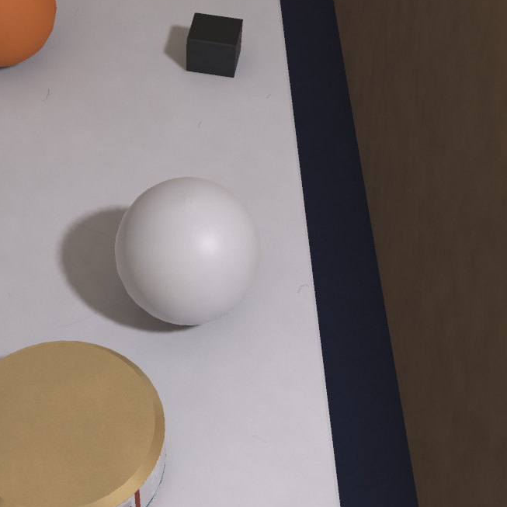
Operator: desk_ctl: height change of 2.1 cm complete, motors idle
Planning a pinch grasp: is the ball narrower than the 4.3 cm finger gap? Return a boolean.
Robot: false
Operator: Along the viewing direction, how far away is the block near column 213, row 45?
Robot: 52.7 cm
